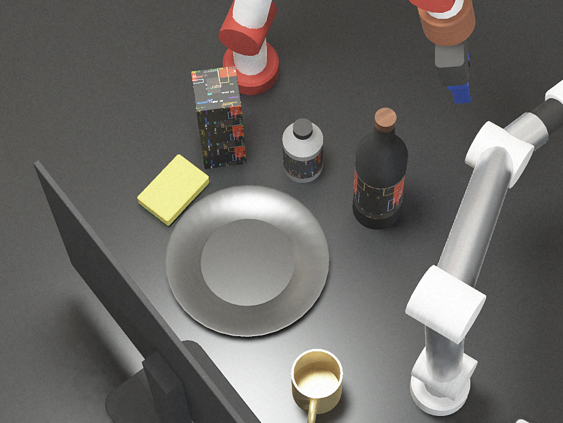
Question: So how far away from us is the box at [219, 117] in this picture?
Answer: ~7.3 feet

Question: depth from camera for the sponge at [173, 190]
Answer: ~7.6 feet

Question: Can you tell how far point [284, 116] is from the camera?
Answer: ~7.9 feet

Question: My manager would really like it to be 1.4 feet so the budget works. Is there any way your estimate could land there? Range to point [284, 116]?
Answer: ~7.9 feet

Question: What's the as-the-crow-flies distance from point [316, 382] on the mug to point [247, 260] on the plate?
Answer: ~0.7 feet

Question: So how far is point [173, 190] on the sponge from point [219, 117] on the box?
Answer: ~0.6 feet

